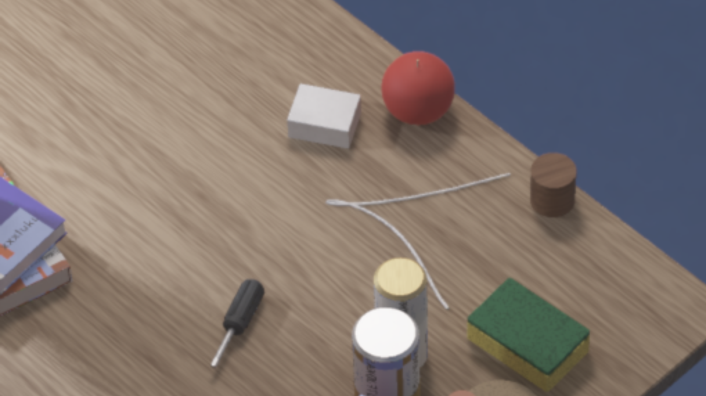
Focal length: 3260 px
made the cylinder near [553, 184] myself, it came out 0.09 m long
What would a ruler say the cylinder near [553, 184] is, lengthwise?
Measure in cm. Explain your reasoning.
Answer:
Physical size ≈ 9.0 cm (given)
No estimate is needed, so the answer is 9.0 cm.
